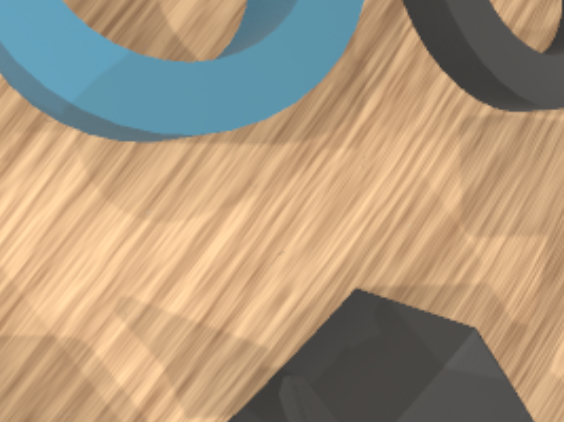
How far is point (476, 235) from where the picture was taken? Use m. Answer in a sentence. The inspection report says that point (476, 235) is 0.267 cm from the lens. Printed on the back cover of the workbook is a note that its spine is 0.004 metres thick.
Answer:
About 0.267 metres, going by the photo. Is 0.267 cm a typo?
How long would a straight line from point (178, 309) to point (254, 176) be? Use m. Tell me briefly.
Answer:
Close to 0.05 metres.
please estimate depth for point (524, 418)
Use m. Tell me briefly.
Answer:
Roughly 0.193 metres from the viewpoint.
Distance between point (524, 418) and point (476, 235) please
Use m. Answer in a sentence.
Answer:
The distance is about 0.09 metres.
